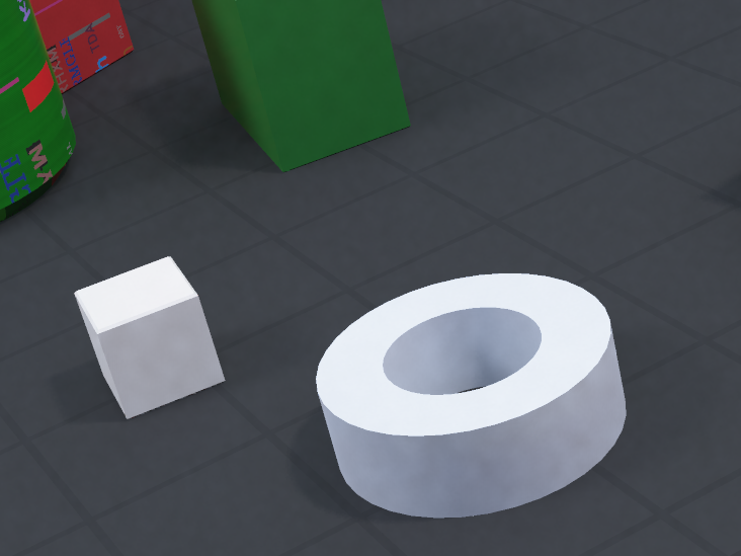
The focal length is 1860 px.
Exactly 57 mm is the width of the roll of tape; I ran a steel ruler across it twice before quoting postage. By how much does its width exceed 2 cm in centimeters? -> 3.7 cm
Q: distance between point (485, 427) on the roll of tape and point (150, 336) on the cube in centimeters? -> 9.6 cm
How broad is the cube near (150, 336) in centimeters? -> 2.5 cm
